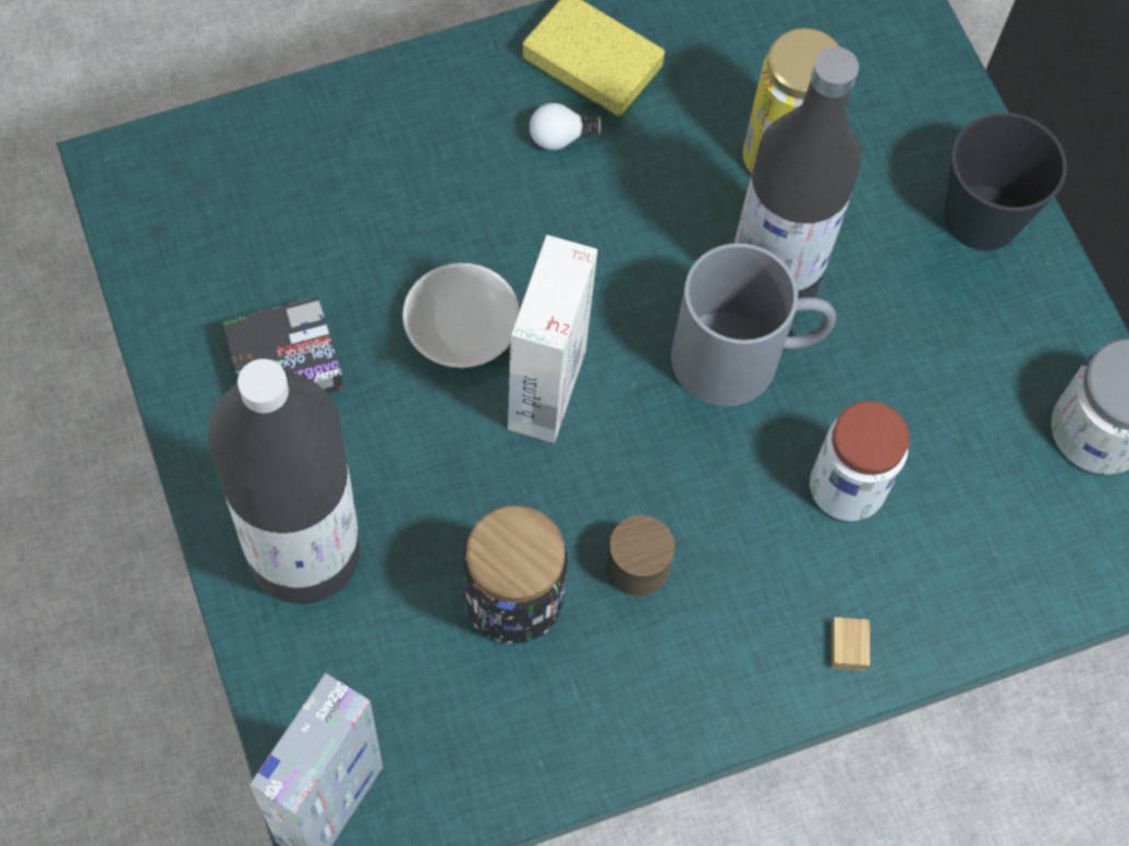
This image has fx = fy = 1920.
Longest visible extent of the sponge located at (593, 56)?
About 0.11 m.
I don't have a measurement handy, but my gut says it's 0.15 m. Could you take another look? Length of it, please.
About 0.11 m.
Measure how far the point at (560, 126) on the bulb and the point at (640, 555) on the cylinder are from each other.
About 0.39 m.
